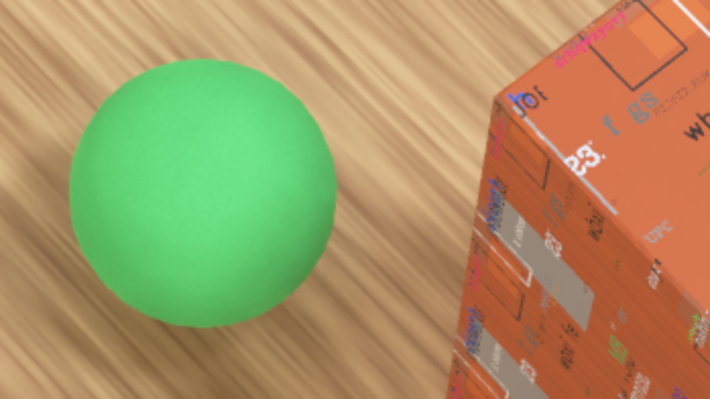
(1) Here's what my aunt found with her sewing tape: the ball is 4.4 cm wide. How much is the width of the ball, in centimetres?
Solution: 4.4
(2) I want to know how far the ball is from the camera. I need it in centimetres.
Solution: 67.9
